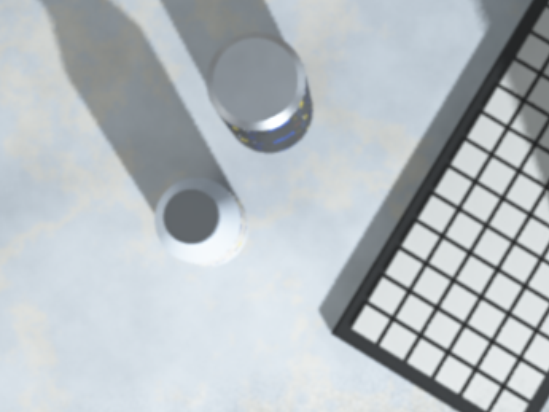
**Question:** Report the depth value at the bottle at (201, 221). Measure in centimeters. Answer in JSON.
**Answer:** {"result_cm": 89.2}

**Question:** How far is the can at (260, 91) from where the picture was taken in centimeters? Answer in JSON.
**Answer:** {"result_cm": 86.6}

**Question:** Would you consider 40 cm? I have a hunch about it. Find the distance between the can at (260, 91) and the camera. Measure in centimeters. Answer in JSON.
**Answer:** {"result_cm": 86.6}

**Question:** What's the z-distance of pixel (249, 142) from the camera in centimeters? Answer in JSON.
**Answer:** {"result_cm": 94.3}

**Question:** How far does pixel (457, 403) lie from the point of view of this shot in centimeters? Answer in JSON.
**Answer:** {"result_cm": 96.9}

